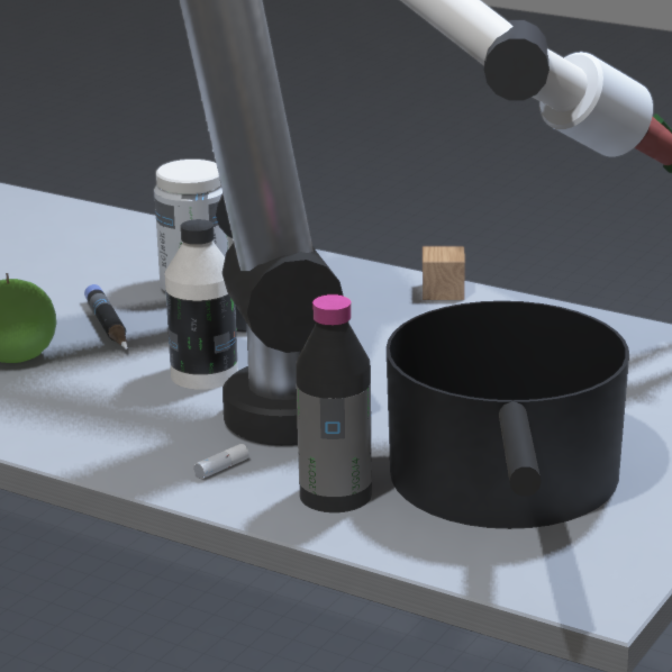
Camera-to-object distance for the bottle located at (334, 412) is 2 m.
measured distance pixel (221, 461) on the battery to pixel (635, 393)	0.5 m
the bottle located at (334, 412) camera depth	2 m
